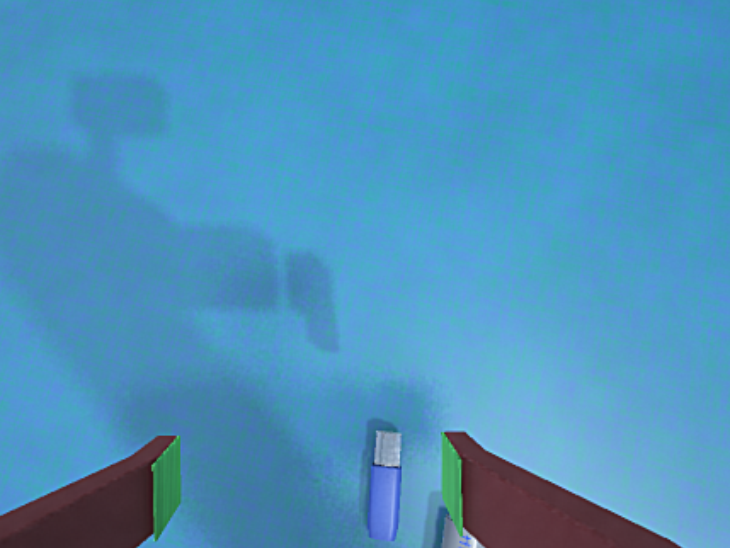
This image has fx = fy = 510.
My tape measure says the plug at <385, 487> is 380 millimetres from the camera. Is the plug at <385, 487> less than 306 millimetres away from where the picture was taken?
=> no
